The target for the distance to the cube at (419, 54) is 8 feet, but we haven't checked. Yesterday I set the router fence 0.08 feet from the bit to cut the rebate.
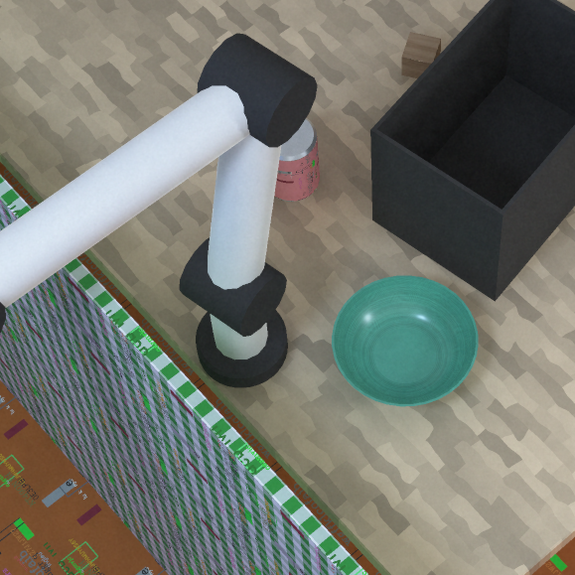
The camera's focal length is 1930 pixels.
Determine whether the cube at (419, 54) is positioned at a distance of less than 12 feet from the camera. Yes
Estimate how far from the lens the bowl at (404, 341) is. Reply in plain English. Measured from the camera, the bowl at (404, 341) is 8 feet away.
